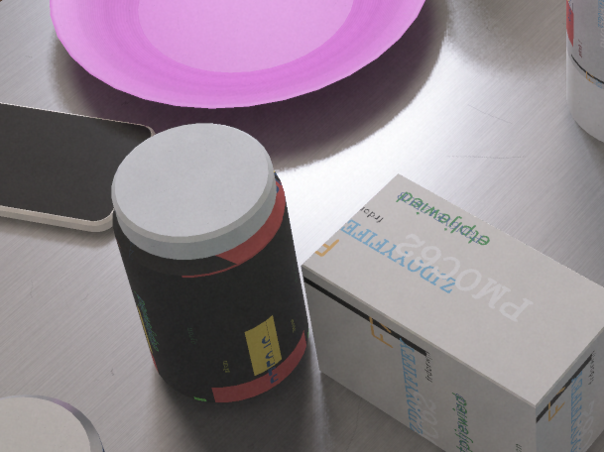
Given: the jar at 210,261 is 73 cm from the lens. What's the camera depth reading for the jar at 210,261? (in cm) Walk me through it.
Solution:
Distance ~ 73.0 cm (from the question)
Answer: 73.0 cm
